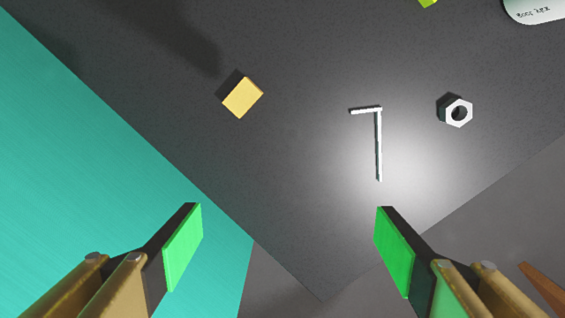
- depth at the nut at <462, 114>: 28 centimeters.
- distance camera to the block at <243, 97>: 27.1 centimeters.
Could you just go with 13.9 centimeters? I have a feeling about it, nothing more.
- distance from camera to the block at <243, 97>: 27.1 centimeters.
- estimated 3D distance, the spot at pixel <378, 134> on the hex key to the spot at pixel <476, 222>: 112.4 centimeters.
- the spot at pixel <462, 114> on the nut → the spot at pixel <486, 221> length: 110.7 centimeters.
